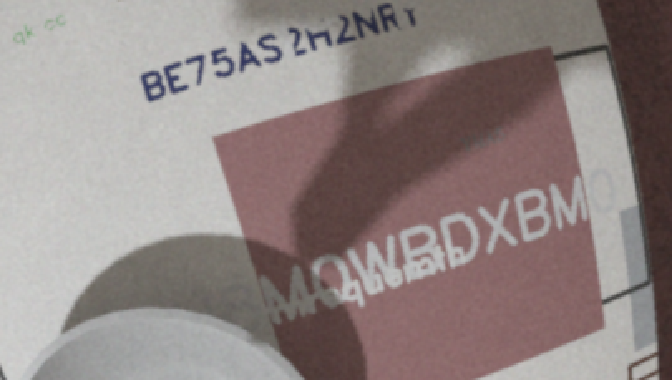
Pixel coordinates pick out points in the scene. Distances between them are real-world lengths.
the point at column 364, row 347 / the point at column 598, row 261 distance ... 98 millimetres
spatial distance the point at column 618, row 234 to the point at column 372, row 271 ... 101 millimetres
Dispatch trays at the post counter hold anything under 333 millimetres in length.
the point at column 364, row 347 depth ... 198 millimetres
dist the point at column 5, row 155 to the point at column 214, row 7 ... 85 millimetres
